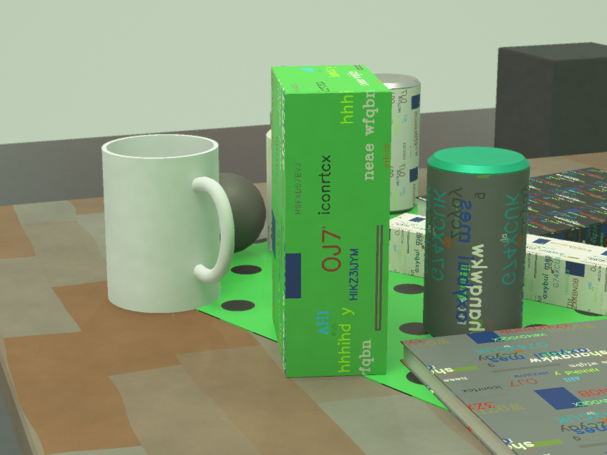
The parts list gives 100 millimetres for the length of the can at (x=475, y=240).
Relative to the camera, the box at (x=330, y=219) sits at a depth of 590 millimetres.
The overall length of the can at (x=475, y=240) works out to 100 millimetres.
